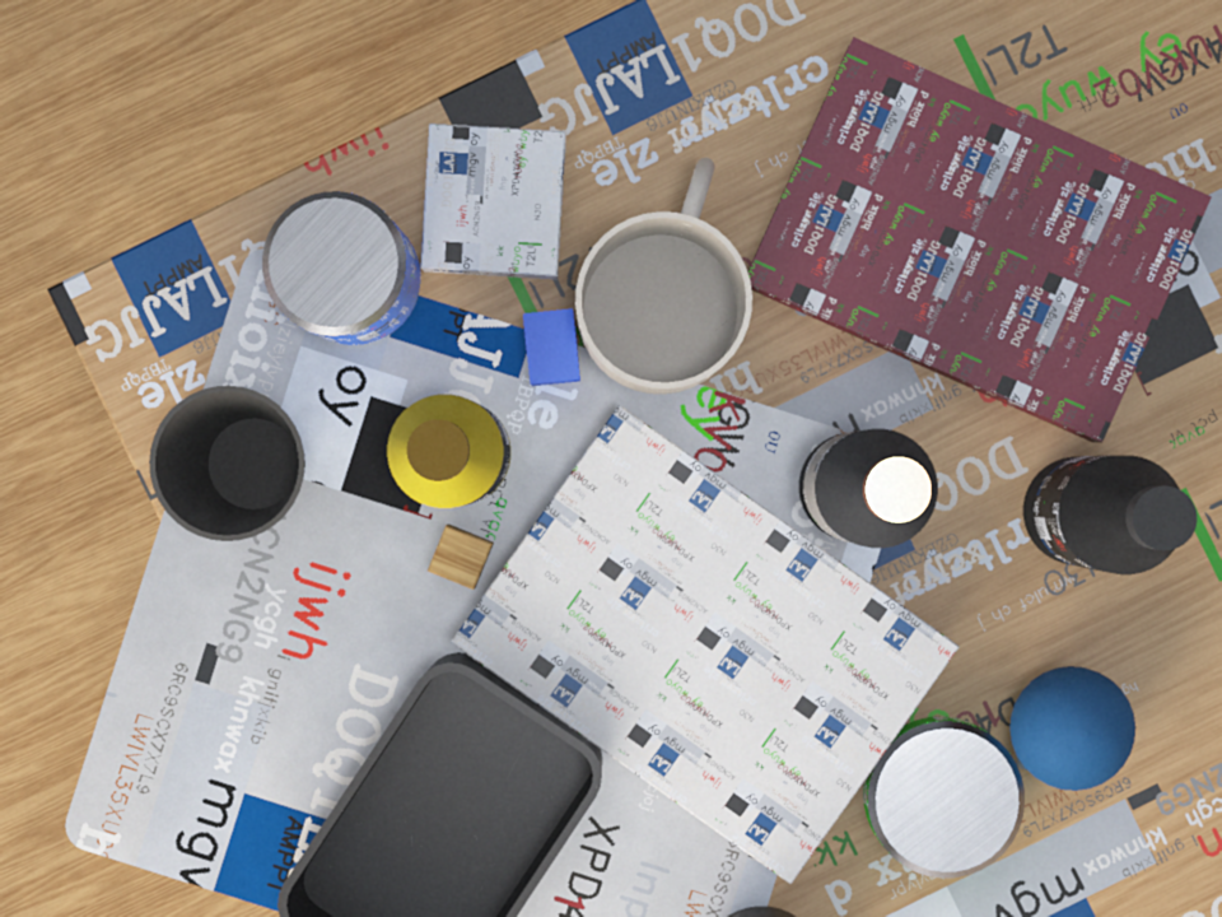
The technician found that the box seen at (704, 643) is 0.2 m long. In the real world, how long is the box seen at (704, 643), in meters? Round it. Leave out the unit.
0.2

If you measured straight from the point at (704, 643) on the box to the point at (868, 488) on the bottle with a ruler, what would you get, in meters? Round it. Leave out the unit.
0.2

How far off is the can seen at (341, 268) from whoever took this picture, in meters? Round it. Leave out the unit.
1.2

